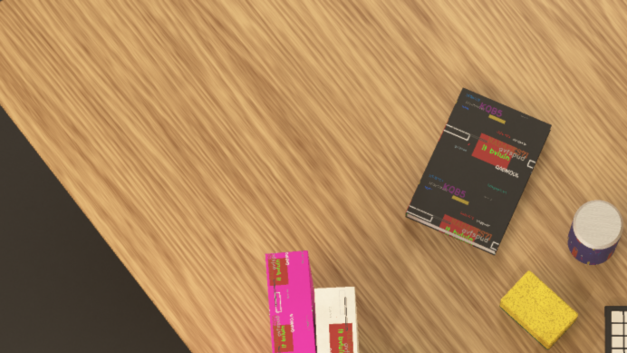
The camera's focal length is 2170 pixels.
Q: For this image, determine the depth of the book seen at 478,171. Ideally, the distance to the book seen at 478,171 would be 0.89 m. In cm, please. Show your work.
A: Real size ~ 22.0 cm
Edge pixels: (449, 235), (507, 106)
Size in the image = sqrt((507 - 449)**2 + (235 - 106)**2) = 141 px
Distance from the camera = focal length * real size / size in the image = 2170 * 22.0 / 141 = 338.6 cm
